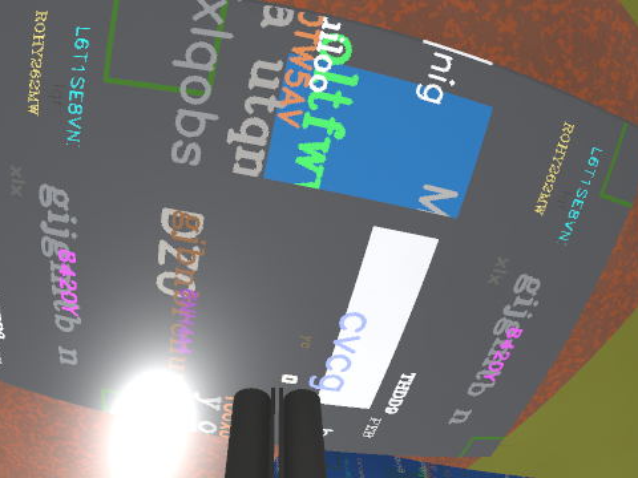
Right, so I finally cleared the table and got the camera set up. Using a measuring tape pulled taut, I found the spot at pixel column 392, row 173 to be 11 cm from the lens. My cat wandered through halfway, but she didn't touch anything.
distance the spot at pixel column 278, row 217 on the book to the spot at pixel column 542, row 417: 17 cm
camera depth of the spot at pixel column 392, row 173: 11 cm
